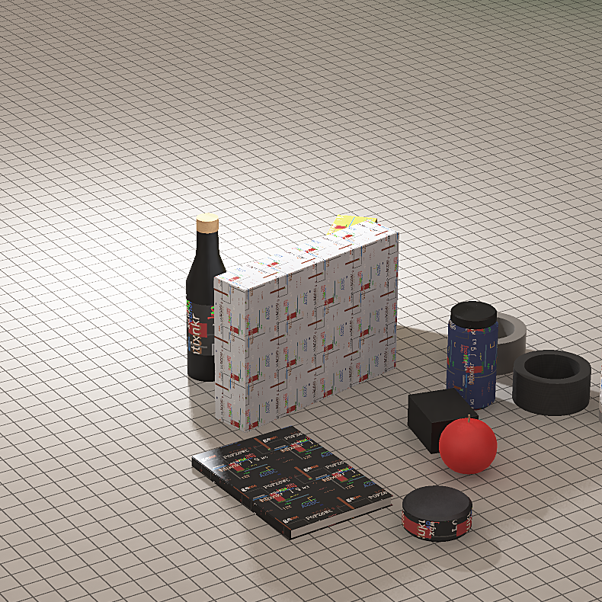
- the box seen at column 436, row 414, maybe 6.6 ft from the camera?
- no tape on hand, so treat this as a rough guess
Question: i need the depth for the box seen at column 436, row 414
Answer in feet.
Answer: about 10 ft

